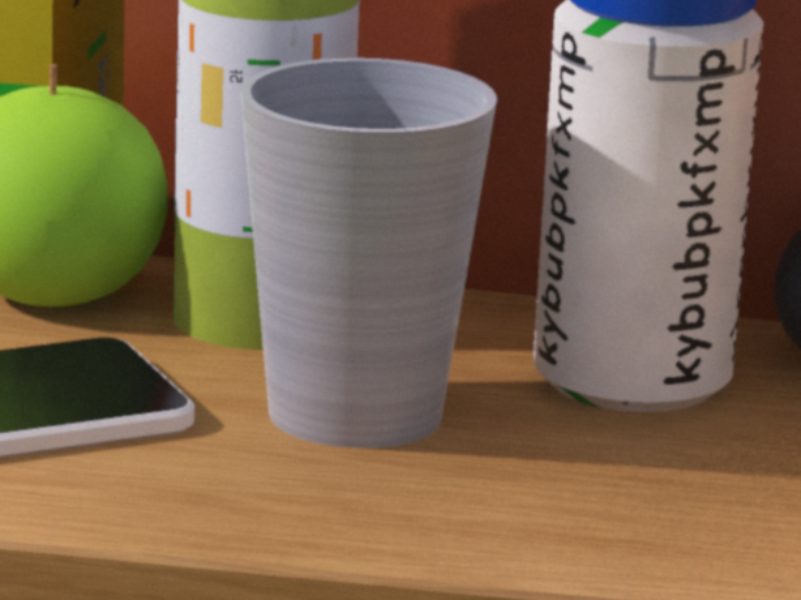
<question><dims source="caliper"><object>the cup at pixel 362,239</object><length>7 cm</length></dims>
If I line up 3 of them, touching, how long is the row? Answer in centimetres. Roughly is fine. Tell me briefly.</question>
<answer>It works out to 21 cm.</answer>
